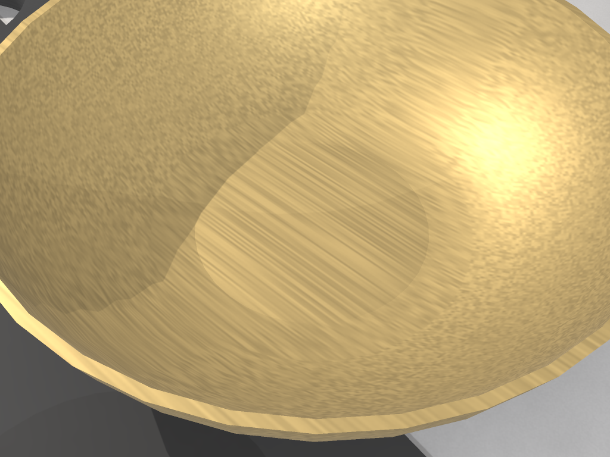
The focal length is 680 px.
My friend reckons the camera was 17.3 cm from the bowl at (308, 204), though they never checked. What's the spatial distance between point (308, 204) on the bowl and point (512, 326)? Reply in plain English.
In the real scene, point (308, 204) on the bowl and point (512, 326) are separated by 8.4 cm, point to point.
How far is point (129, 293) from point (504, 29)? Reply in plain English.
In the real scene, point (129, 293) and point (504, 29) are separated by 15.8 cm, point to point.
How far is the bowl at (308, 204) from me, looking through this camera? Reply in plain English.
The bowl at (308, 204) sits 24 cm from the camera.
